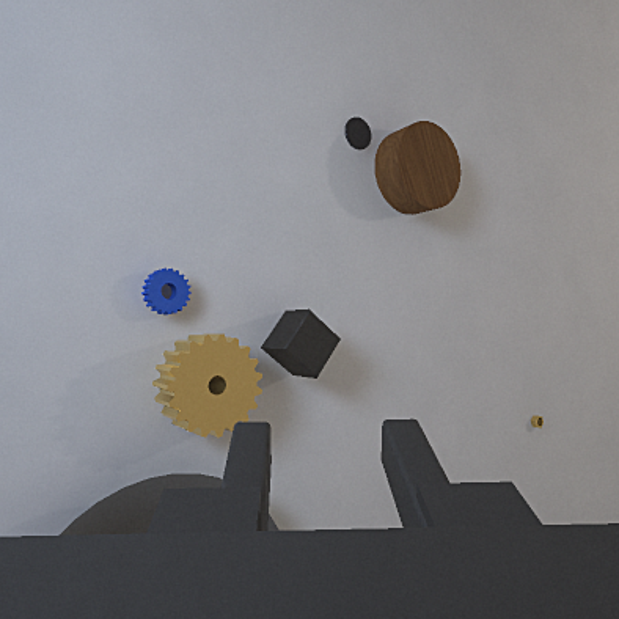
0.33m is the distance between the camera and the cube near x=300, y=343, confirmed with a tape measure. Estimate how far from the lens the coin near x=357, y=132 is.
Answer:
0.398m
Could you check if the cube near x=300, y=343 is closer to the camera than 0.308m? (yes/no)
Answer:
no
